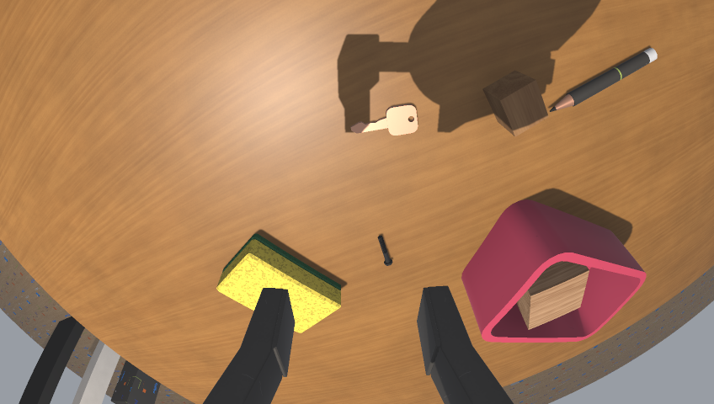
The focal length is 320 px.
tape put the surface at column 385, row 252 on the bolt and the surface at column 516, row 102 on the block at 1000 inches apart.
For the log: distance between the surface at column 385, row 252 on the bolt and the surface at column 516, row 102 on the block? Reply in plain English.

That 1000 inches doesn't fit this picture. I'd estimate 5.8 inches.

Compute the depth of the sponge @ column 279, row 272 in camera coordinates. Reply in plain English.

9 inches.

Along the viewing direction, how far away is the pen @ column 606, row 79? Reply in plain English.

Around 6.5 inches.

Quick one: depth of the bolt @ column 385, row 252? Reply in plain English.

9.8 inches or so.

